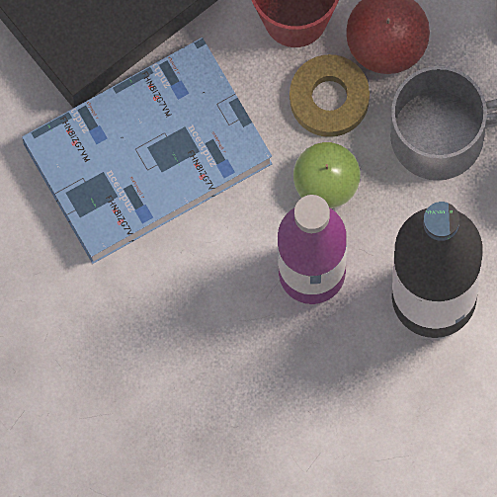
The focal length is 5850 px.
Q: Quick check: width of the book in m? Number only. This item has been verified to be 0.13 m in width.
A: 0.13
